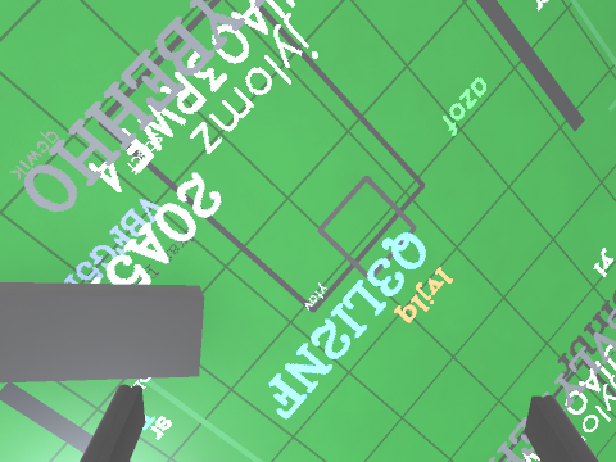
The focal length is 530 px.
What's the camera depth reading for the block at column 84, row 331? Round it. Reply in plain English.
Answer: The block at column 84, row 331 has a depth from the camera of 23 centimeters.
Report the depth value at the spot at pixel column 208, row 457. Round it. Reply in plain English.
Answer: Along the camera's viewing axis, the spot at pixel column 208, row 457 is 29 centimeters out.
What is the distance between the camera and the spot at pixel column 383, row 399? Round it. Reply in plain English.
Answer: The depth of the spot at pixel column 383, row 399 is 31 centimeters.
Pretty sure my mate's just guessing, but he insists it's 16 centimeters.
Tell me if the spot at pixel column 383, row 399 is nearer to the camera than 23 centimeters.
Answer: No.
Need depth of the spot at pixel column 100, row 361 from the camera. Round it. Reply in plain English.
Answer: The spot at pixel column 100, row 361 is at a depth of 24 centimeters.
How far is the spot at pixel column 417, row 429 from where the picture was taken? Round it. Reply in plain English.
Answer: The spot at pixel column 417, row 429 has a depth from the camera of 32 centimeters.
